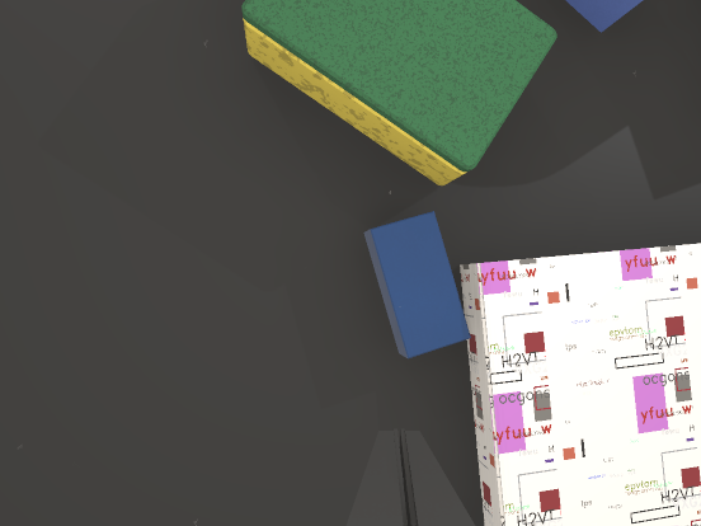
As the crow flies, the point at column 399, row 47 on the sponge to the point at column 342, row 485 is 15.4 cm.
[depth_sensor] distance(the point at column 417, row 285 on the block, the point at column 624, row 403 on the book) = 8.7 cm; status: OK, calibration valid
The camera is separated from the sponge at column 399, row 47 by 17.6 cm.
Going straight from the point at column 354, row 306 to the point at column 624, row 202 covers 11.8 cm.
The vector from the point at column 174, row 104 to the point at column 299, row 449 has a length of 13.3 cm.
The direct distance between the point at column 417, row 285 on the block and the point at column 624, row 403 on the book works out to 8.7 cm.
